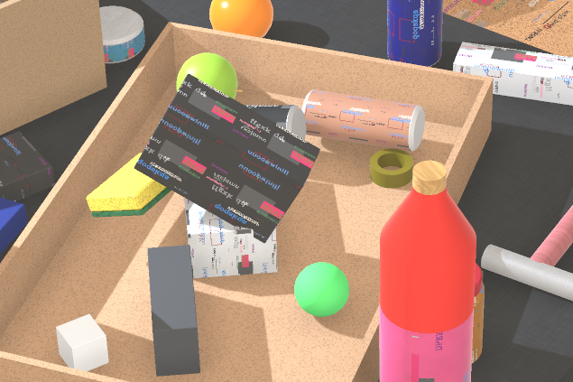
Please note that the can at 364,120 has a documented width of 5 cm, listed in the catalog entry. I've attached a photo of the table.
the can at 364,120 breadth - 5 cm
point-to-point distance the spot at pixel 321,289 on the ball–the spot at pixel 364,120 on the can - 27 cm
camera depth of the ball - 202 cm
